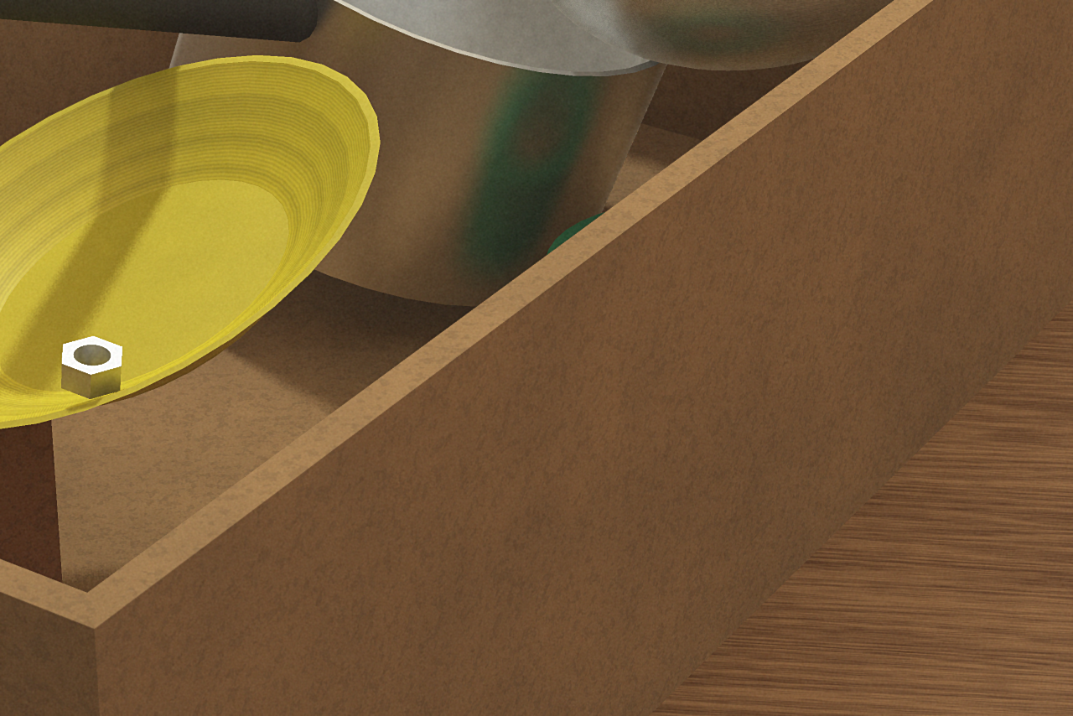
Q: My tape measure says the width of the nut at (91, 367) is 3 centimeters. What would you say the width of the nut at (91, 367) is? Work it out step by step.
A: Real span ≈ 3.0 cm (given)
No estimate is needed, so the answer is 3.0 cm.
